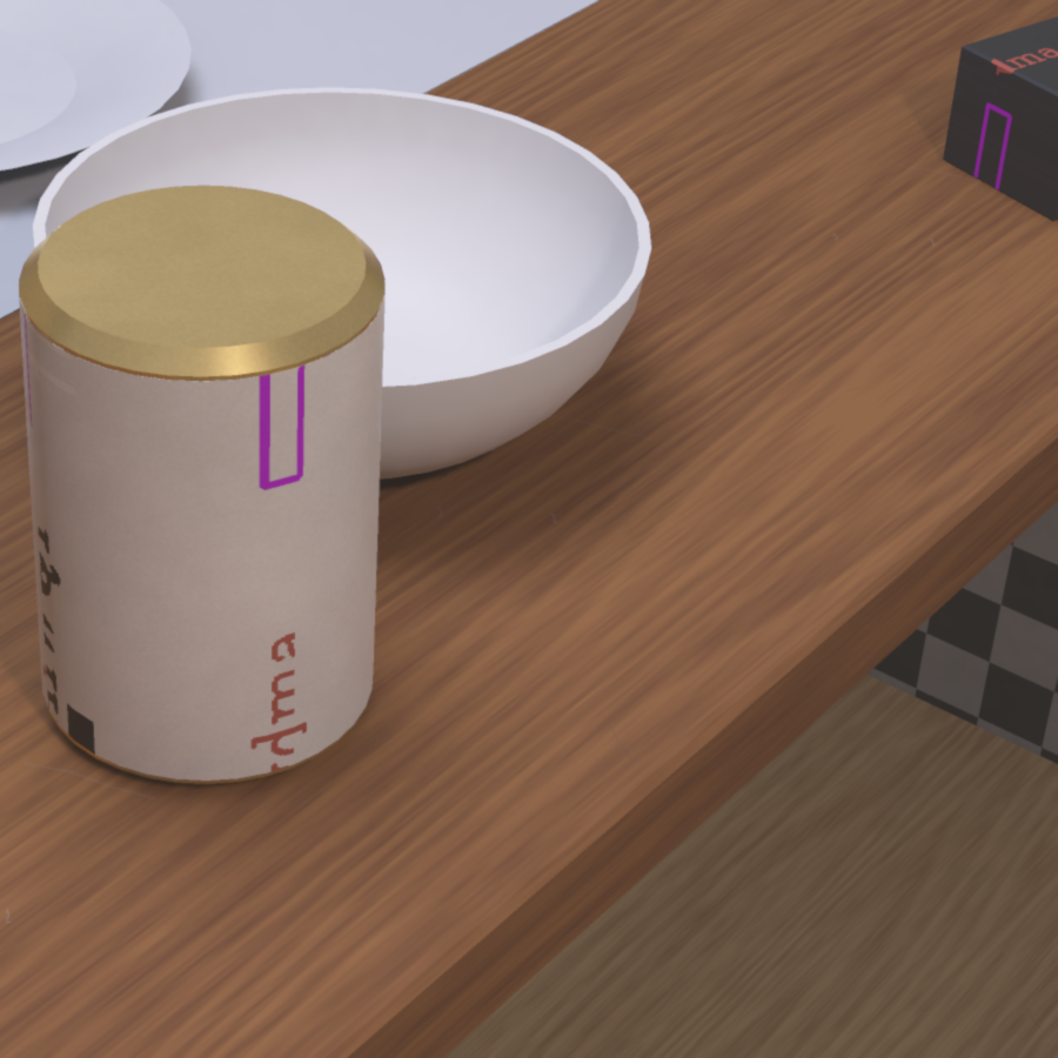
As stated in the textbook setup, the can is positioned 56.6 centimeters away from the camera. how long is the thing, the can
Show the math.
Depth = 56.6 cm, as given
Edge pixels: (202, 186), (202, 784)
Apparent size = 784 - 186 = 598 px
Focal length ≈ 2660 px
Actual size = depth * apparent size / focal length = 56.6 * 598 / 2660 = 12.7 cm
